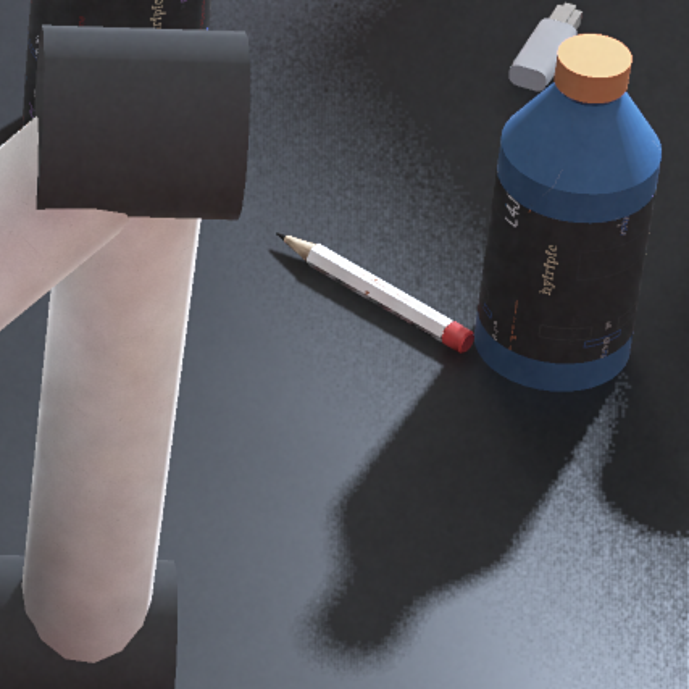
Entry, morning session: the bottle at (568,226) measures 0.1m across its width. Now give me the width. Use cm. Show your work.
Physical size = 10.0 cm (your figure)
There's nothing to calculate: the width is 10.0 cm.
